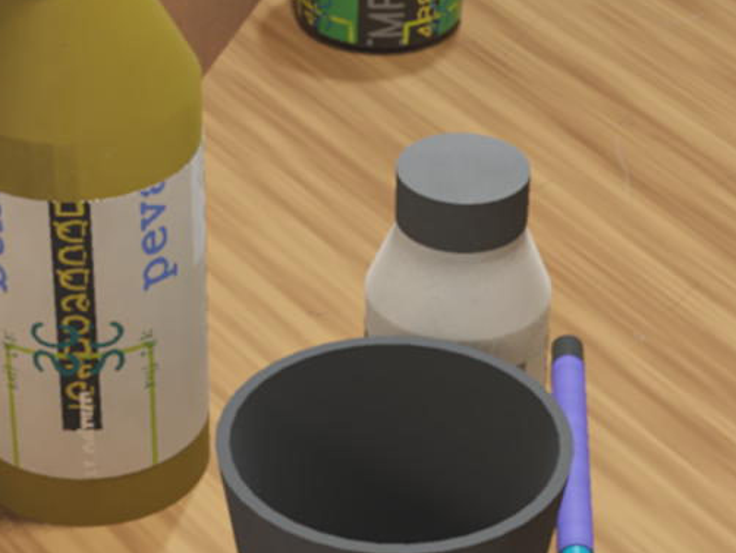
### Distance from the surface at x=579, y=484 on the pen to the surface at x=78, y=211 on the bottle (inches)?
5.7

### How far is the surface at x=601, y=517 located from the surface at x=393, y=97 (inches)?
8.2

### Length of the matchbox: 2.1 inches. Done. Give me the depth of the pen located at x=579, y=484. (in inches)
26

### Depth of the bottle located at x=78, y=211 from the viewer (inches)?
24

